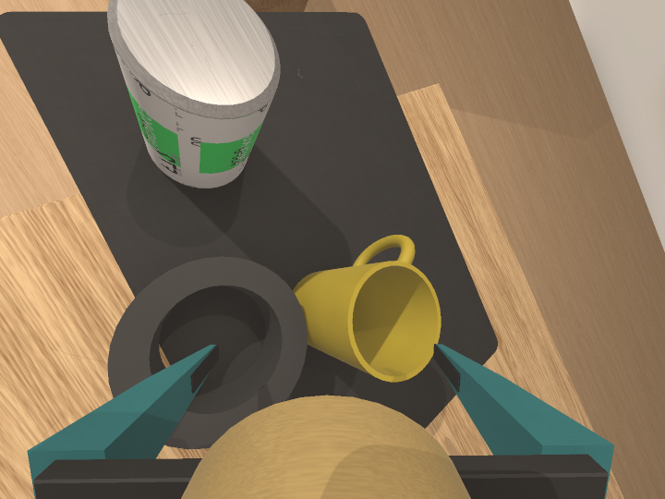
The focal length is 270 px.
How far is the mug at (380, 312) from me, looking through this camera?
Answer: The camera is separated from the mug at (380, 312) by 9.1 inches.
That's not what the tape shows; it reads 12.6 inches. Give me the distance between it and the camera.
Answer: Measured from the camera, the mug at (380, 312) is 12.6 inches away.
